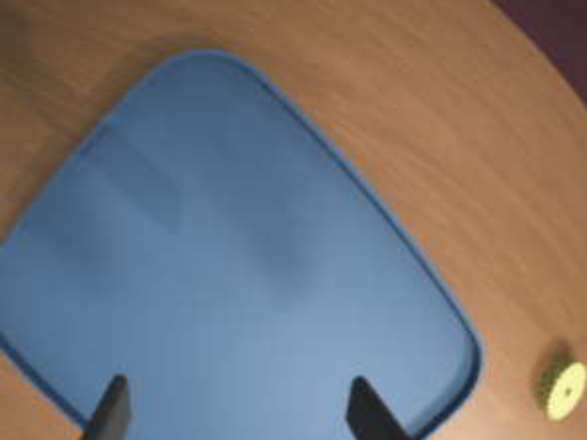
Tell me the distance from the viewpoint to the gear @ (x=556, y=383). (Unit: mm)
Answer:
approximately 214mm
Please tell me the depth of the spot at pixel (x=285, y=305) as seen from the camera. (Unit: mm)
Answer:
approximately 190mm
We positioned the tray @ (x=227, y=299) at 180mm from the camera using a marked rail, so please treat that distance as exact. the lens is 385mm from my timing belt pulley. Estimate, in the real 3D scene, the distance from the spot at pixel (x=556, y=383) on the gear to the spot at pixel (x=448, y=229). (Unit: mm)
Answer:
approximately 153mm
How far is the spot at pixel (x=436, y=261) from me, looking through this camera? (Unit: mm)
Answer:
approximately 201mm
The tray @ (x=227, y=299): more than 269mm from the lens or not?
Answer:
no
